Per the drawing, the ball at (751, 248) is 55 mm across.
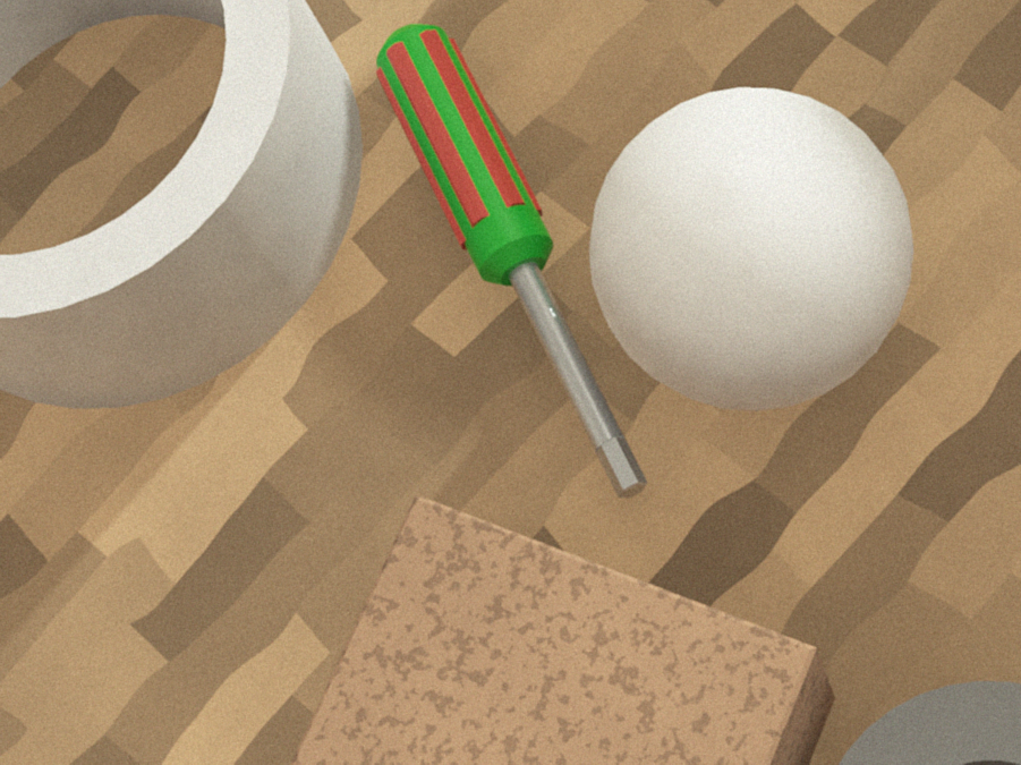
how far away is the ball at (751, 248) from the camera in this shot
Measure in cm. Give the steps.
Physical span = 5.5 cm (given)
Endpoints: (637, 362), (865, 134)
Apparent span = √((865 - 637)² + (362 - 134)²) = 322 px
Focal length ≈ 2200 px
Distance from the camera = focal length × physical span / apparent span = 2200 × 5.5 / 322 = 37.6 cm
